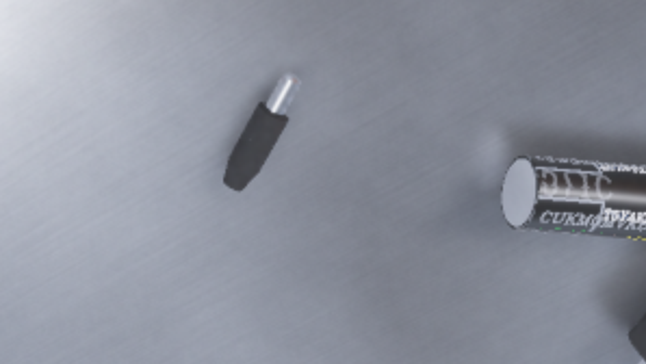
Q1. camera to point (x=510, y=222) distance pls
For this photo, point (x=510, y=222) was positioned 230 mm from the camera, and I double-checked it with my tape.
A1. 230 mm

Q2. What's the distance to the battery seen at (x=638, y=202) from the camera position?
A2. 224 mm

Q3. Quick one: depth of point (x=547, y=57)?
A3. 221 mm

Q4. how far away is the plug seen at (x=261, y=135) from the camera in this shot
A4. 206 mm

